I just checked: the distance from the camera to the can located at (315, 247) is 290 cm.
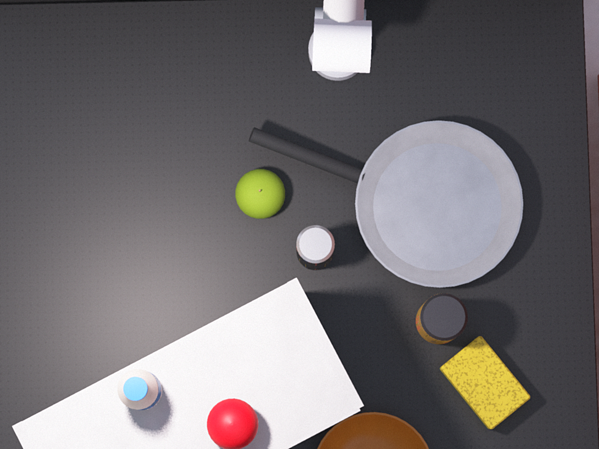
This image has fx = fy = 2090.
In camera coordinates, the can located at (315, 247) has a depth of 290 cm.
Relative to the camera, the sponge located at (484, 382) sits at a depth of 298 cm.
